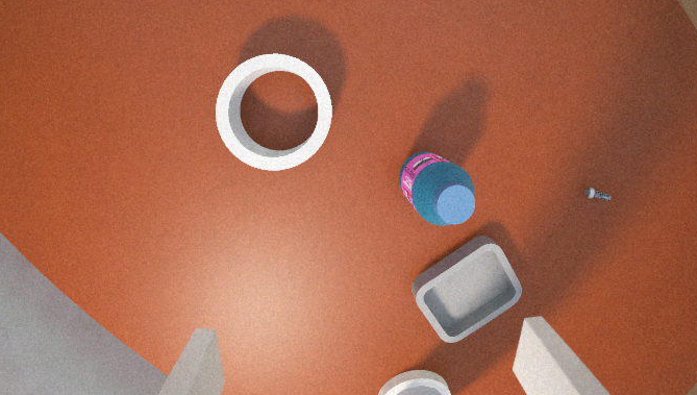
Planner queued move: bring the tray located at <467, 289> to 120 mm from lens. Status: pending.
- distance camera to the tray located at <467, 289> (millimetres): 433
